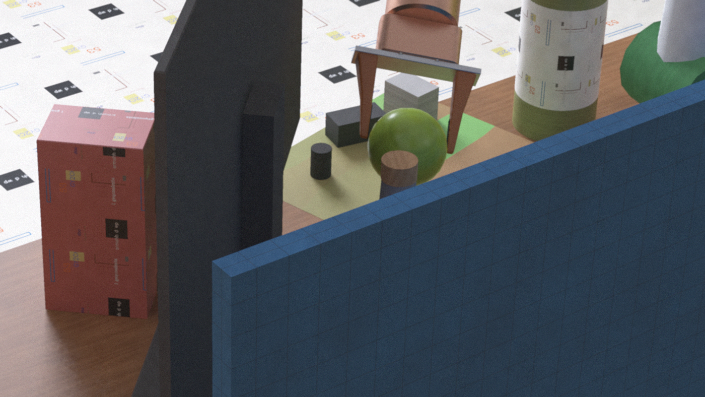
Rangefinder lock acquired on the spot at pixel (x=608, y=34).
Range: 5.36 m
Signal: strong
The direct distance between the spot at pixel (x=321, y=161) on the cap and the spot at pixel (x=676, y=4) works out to 0.48 m.
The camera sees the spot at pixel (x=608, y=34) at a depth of 5.36 m.
